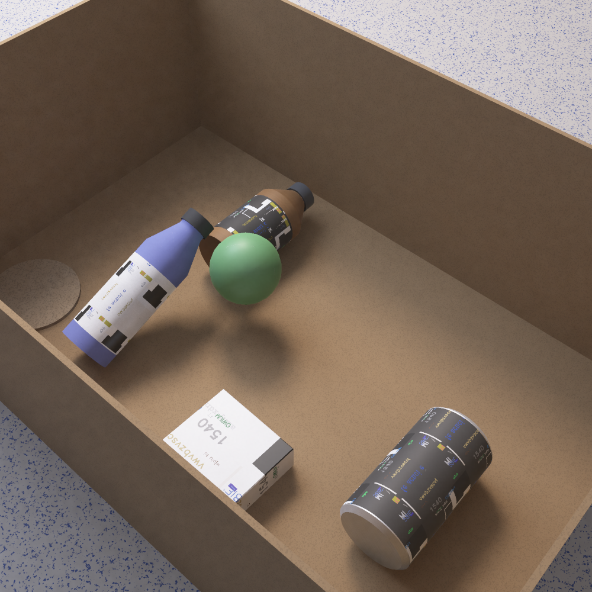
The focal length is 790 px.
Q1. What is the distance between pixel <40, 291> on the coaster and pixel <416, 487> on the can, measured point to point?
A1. Roughly 0.426 m.

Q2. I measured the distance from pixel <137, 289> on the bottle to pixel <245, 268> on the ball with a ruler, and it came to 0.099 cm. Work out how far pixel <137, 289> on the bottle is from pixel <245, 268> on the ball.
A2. About 0.099 m, going by the photo. Is 0.099 cm a typo?

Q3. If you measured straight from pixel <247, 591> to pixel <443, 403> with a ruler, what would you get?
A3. Roughly 0.282 m.

